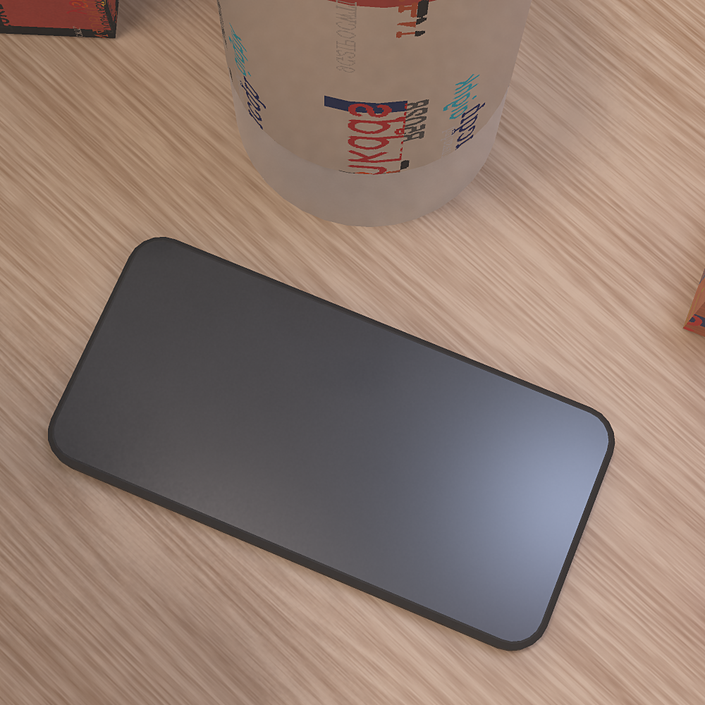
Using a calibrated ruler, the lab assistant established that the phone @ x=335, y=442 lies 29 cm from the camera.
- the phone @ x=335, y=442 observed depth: 29 cm
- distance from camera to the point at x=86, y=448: 28.9 cm
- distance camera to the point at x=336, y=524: 28.6 cm
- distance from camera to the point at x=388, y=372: 29.4 cm
